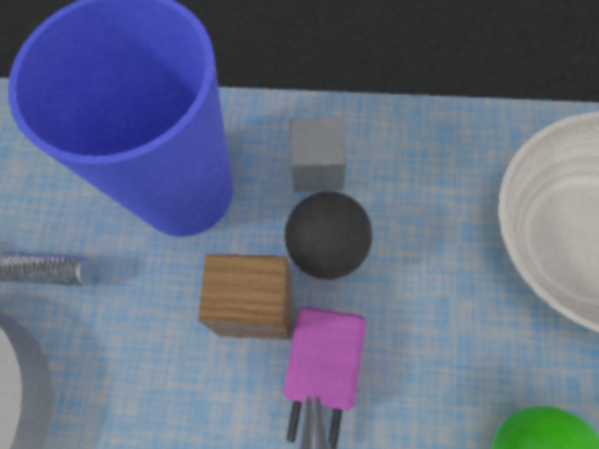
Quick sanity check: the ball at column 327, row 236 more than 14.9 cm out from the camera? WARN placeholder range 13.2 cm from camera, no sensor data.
Yes.

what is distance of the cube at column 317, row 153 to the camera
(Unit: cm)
22.9

